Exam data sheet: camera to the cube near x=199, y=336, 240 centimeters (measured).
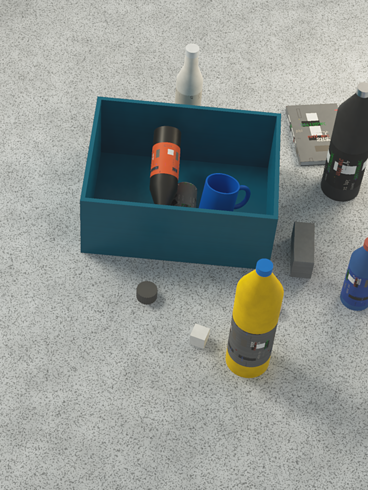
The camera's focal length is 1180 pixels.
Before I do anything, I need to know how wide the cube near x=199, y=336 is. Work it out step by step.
Depth ≈ 240.0 cm (as stated)
Opposite edges: (191, 333), (207, 339)
Size in pixels = sqrt((207 - 191)^2 + (339 - 333)^2) = 17 px
True size = depth * size in pixels / focal length = 240.0 * 17 / 1180 = 3.5 cm
